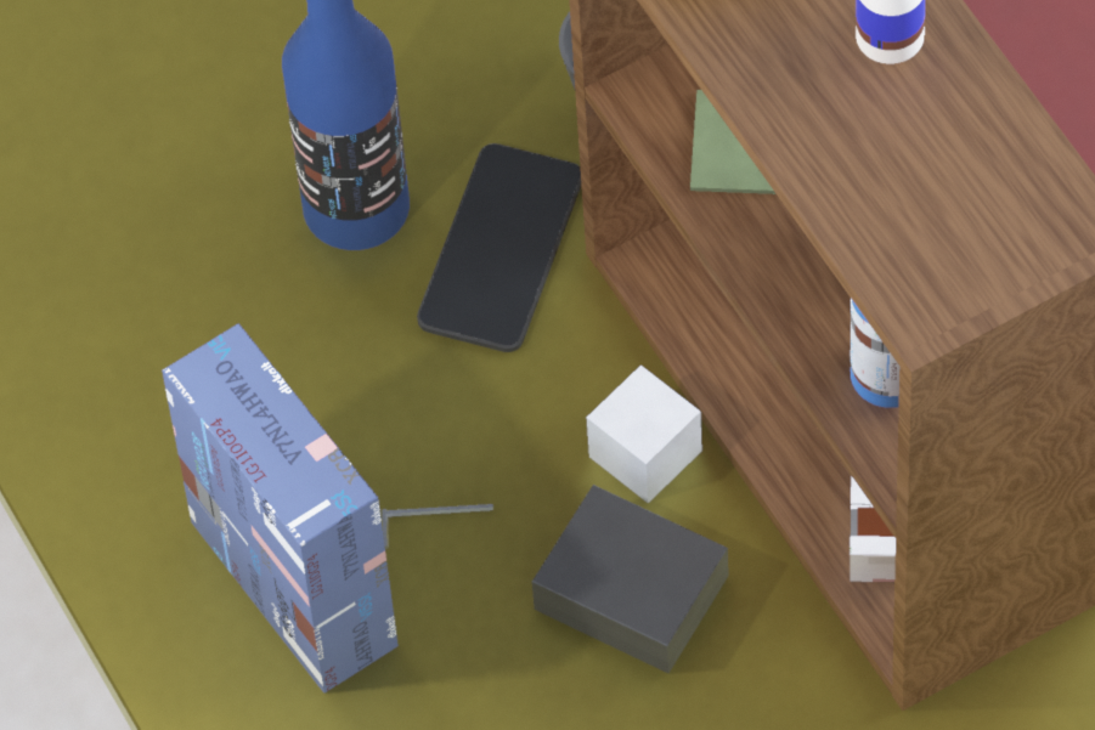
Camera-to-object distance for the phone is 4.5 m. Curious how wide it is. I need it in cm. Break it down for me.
Depth ≈ 450.0 cm (your figure)
Opposite edges: (450, 228), (551, 266)
Size in pixels = √((551 - 450)² + (266 - 228)²) = 108 px
Focal length ≈ 5790 px
True size = depth × size in pixels / focal length = 450.0 × 108 / 5790 = 8.4 cm
